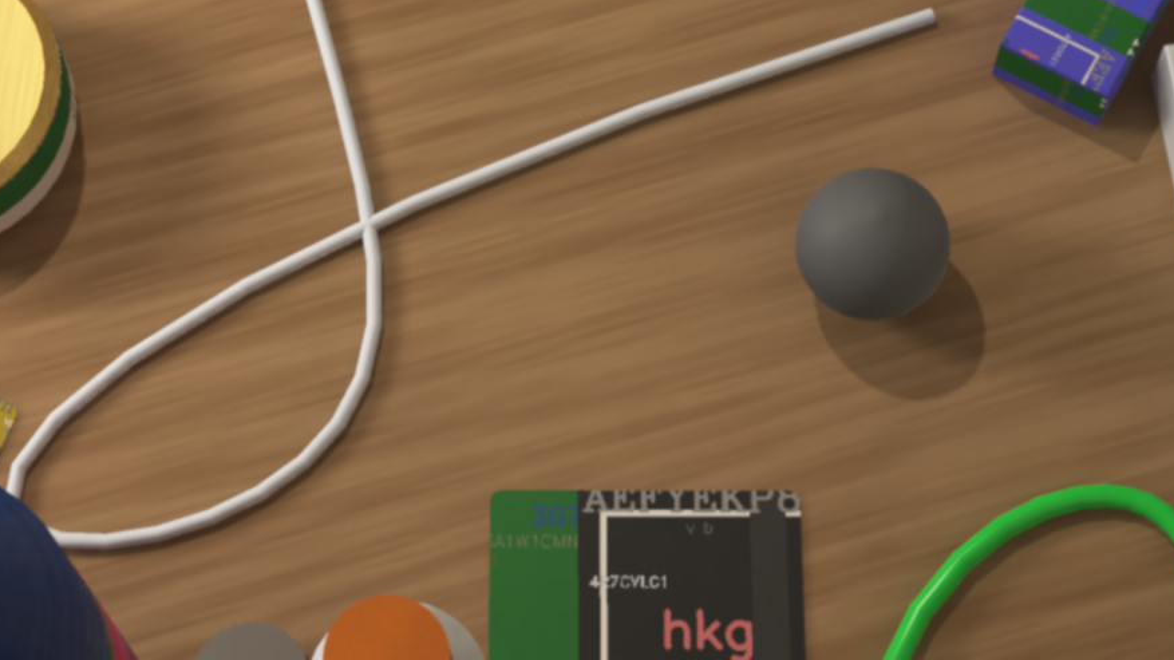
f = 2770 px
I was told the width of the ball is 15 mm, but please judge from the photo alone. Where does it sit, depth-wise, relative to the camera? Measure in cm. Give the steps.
Real size ≈ 4.2 cm
Opposite edges: (795, 244), (949, 244)
Apparent size = 949 − 795 = 154 px
Distance from the camera = focal length × real size ÷ apparent size = 2770 × 4.2 ÷ 154 = 75.5 cm
